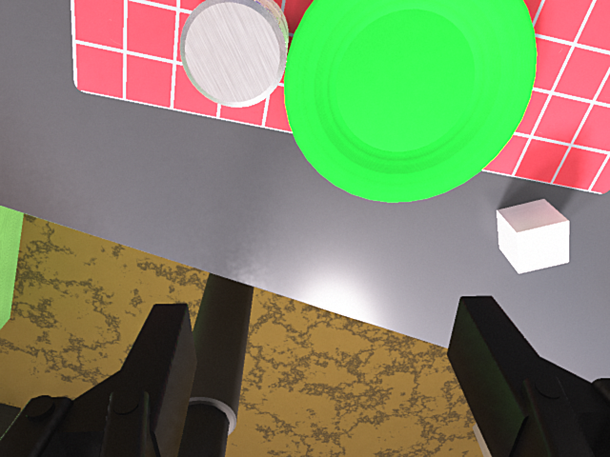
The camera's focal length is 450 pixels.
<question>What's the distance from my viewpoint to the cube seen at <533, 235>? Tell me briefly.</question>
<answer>Somewhere near 43cm.</answer>
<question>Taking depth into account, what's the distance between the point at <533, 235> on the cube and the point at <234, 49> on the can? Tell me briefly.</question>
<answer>It's about 32.6cm.</answer>
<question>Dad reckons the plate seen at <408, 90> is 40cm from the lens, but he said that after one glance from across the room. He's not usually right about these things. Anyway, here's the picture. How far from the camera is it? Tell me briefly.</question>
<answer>40.4cm.</answer>
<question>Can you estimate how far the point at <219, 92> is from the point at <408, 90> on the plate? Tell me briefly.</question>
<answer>Straight line: 19.3cm.</answer>
